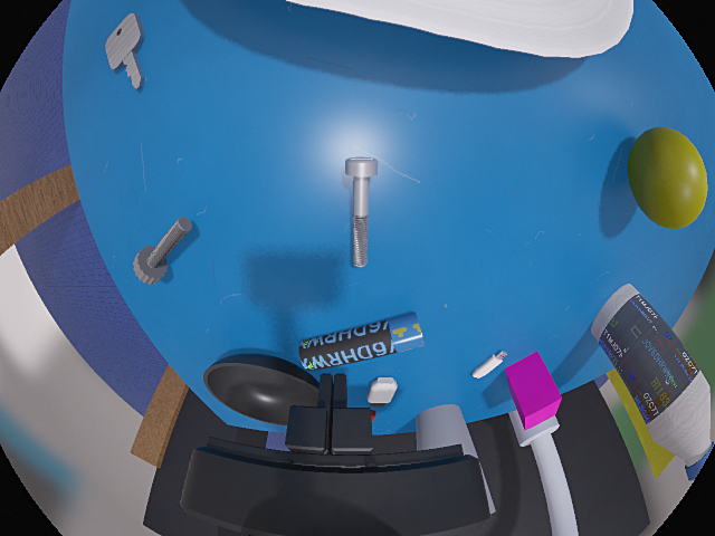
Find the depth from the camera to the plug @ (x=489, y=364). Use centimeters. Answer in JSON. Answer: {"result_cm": 15.3}
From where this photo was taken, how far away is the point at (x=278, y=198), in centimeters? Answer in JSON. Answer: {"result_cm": 9.3}
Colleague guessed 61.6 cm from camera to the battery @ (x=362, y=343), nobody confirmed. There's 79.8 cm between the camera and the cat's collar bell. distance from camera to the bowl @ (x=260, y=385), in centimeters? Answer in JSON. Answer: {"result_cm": 16.5}
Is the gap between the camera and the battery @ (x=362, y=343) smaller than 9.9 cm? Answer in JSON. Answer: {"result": false}
